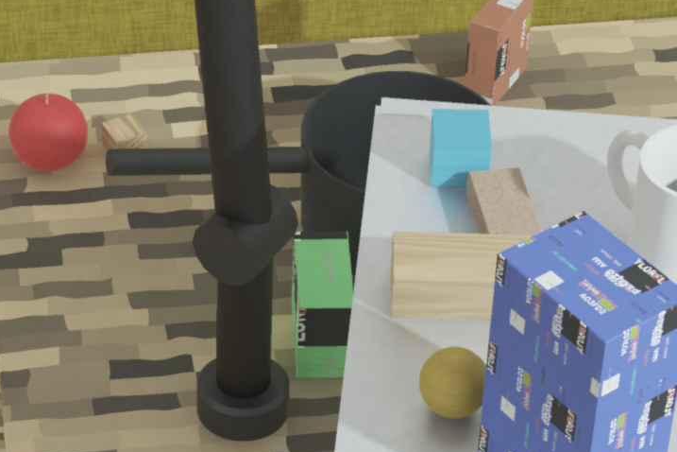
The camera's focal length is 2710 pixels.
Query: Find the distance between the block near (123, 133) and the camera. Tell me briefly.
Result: Estimated at 235 centimetres.
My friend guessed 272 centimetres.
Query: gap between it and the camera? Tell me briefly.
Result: 235 centimetres.
